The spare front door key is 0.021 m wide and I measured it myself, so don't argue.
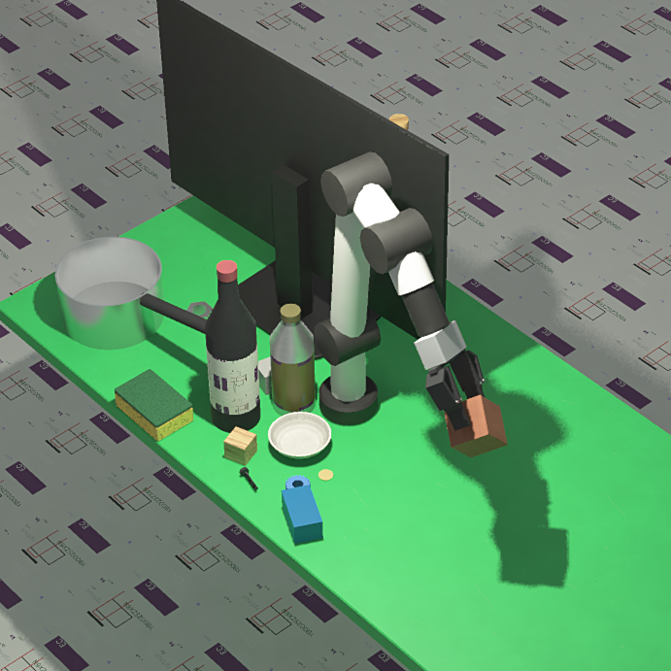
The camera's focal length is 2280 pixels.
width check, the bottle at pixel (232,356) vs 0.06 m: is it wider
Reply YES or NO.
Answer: YES
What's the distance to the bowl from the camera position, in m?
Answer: 3.45 m or so.
